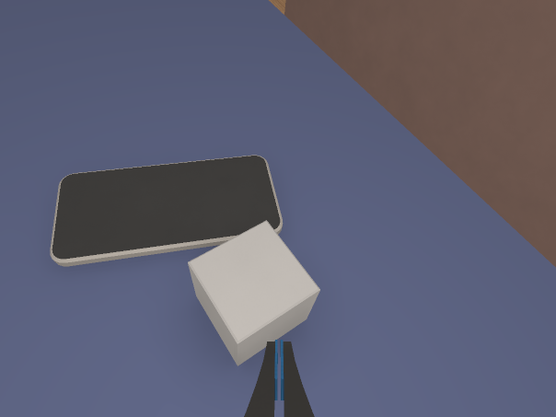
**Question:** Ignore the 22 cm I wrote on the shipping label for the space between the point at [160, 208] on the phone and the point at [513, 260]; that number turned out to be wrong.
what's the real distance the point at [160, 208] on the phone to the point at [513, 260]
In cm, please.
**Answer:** 25.8

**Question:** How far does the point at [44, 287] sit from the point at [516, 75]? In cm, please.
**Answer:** 62.3

